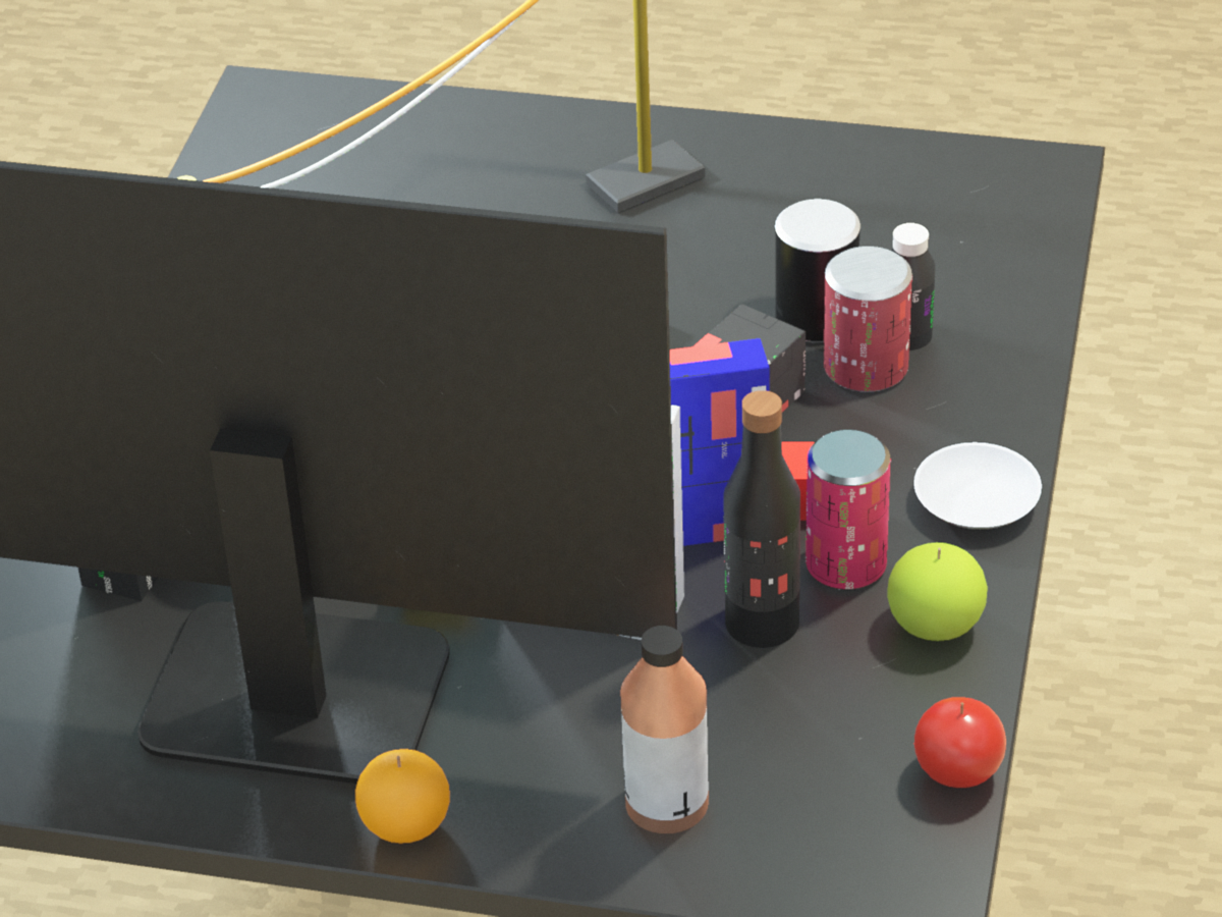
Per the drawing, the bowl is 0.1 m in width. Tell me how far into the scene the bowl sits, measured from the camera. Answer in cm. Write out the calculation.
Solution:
Physical span = 10.0 cm (given)
Endpoints: (914, 486), (1040, 486)
Span in pixels = 1040 - 914 = 126 px
Focal length ≈ 3100 px
Distance from the camera = focal length × physical span / span in pixels = 3100 × 10.0 / 126 = 246.0 cm
